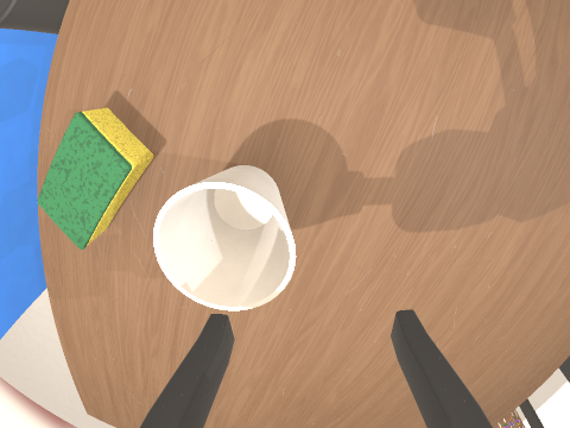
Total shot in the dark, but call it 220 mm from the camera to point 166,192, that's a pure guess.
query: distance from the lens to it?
Roughly 210 mm.
